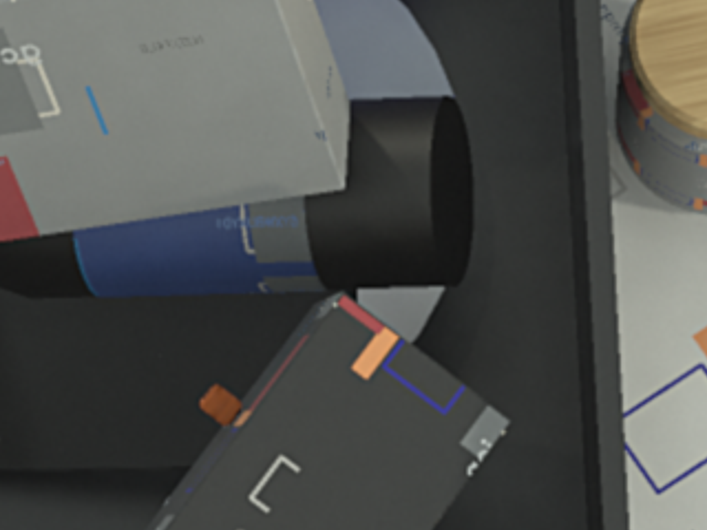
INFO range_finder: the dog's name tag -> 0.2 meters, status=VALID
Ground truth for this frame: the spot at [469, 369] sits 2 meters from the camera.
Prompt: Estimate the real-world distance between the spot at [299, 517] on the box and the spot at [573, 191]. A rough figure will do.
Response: 0.2 meters

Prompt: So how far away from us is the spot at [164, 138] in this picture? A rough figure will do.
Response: 1.8 meters

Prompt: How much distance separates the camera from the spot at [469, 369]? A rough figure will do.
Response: 2 meters

